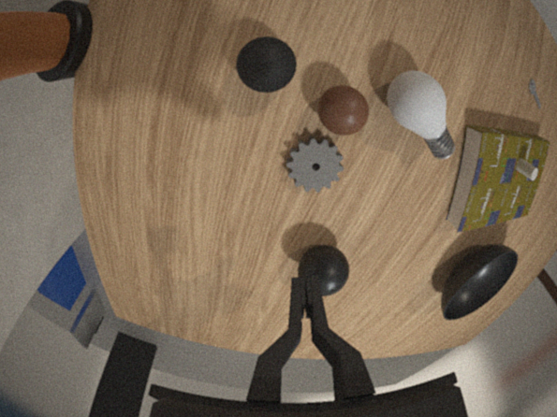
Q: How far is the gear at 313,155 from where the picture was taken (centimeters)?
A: 18.9 centimetres
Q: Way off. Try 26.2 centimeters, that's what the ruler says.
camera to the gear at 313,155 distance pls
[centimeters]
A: 26.2 centimetres
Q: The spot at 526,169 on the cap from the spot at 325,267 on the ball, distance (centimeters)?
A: 37.9 centimetres
